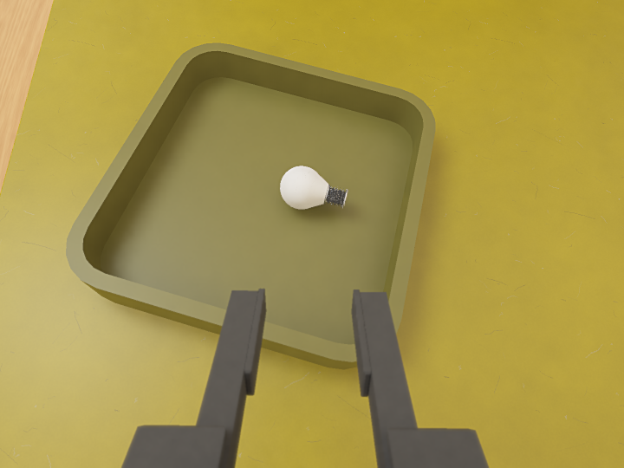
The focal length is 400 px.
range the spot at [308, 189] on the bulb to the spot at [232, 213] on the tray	5 centimeters.
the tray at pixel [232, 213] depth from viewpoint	24.2 centimeters.
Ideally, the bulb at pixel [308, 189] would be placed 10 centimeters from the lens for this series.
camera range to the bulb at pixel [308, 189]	22.7 centimeters.
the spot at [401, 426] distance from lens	8.6 centimeters.
